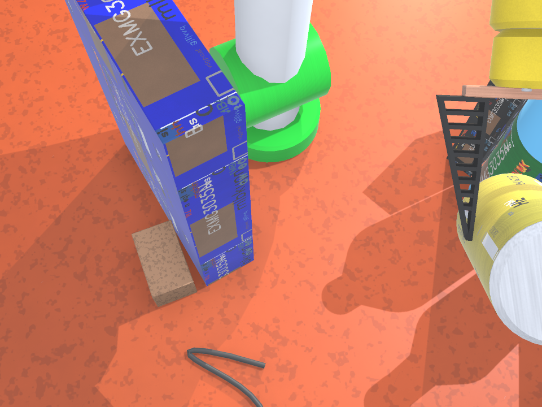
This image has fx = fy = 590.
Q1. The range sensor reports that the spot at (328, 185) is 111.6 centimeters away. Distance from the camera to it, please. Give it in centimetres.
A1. 111.6 centimeters

